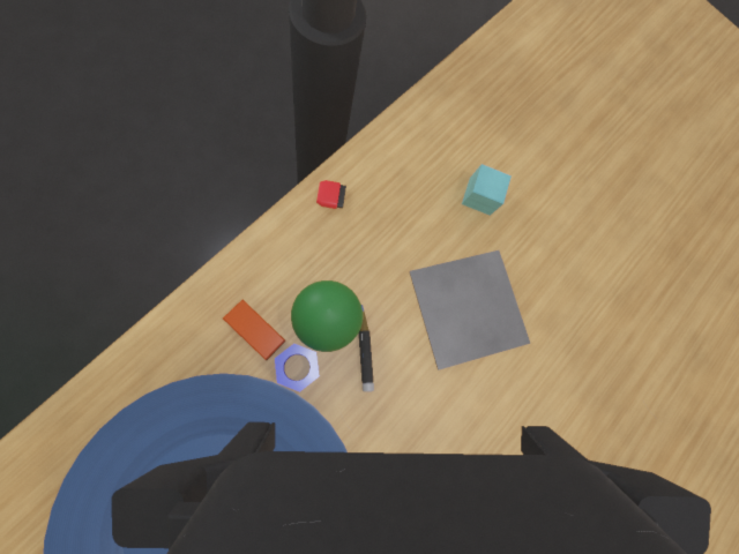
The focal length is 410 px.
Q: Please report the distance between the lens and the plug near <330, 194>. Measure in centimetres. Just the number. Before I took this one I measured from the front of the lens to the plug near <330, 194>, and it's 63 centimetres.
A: 63
